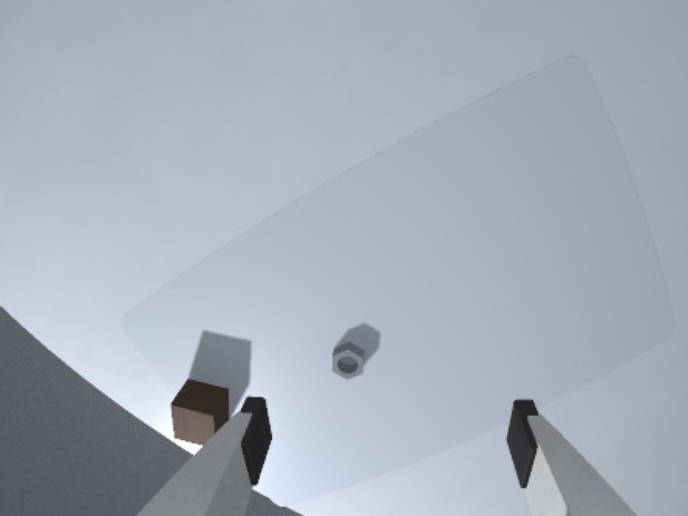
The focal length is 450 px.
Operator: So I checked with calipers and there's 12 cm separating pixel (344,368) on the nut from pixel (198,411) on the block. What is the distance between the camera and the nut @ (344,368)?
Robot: 33.1 cm
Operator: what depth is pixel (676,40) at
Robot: 22.9 cm
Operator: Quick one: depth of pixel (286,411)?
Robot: 35.9 cm
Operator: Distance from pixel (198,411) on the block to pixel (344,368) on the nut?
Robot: 12 cm
